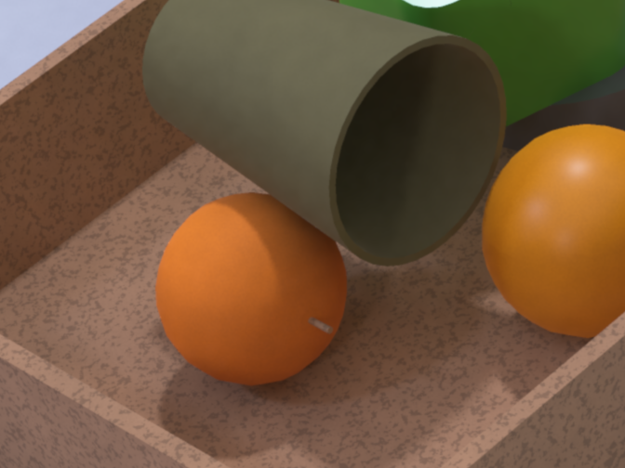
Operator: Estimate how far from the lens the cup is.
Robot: I'd say 1.22 meters.
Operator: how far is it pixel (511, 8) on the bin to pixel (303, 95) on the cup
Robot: Close to 0.1 meters.
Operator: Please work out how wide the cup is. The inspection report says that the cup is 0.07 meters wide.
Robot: According to the information above, 0.07 meters.
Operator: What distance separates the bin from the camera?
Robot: It's 1.2 meters away.
